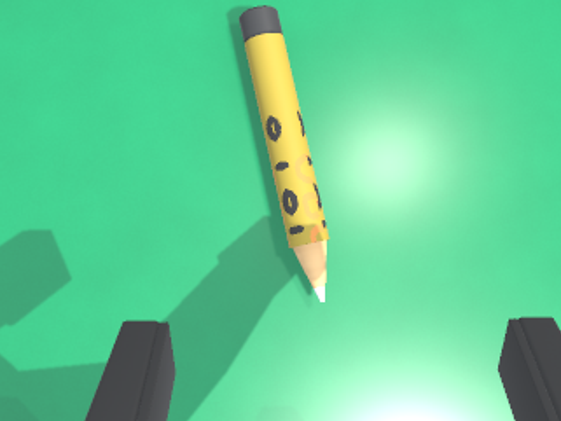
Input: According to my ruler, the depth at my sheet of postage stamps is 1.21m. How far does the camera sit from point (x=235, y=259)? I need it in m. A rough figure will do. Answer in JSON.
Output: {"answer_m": 0.23}
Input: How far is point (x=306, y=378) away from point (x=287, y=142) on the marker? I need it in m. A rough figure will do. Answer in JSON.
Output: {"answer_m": 0.08}
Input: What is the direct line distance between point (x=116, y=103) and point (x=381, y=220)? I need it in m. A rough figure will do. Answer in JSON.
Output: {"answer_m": 0.1}
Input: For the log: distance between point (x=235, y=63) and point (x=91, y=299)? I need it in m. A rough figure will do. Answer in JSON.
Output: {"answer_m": 0.09}
